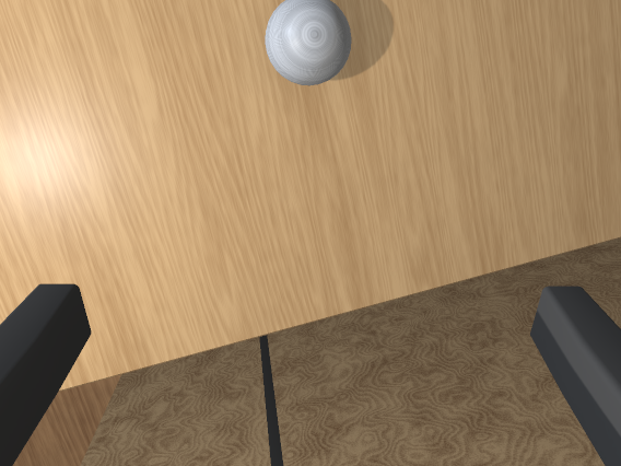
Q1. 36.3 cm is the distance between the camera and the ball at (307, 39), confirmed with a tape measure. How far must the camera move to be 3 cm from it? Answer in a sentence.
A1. Going by the figure you gave, it's 33.3 cm.

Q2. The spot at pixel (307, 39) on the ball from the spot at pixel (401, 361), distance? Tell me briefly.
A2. 66 cm

